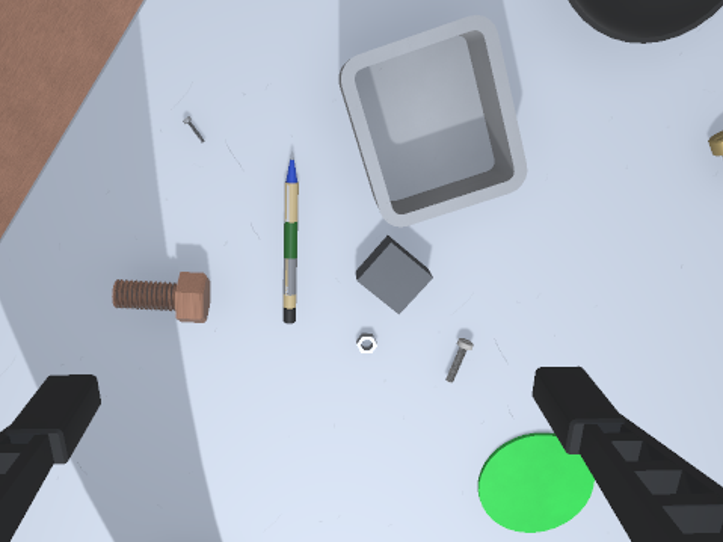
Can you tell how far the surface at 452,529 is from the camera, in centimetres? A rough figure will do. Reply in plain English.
The z-distance from the camera to the surface at 452,529 is 49 centimetres.

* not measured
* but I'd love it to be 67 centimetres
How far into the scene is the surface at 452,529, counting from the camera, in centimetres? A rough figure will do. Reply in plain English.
The surface at 452,529 sits 49 centimetres from the camera.

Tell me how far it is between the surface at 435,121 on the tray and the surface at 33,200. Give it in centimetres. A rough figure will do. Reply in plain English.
The straight-line distance between the surface at 435,121 on the tray and the surface at 33,200 is 27 centimetres.

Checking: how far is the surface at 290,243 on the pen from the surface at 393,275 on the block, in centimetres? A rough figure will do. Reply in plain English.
The segment joining the surface at 290,243 on the pen and the surface at 393,275 on the block has a length of 7 centimetres.

